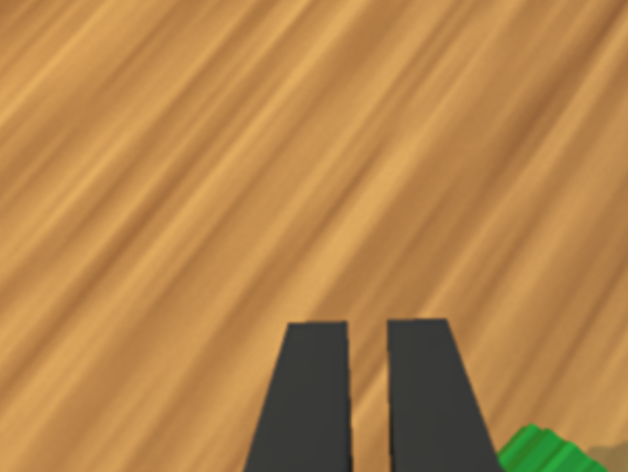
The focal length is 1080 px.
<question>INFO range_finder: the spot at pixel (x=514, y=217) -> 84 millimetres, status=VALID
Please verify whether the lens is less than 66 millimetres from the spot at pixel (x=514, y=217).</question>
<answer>No.</answer>
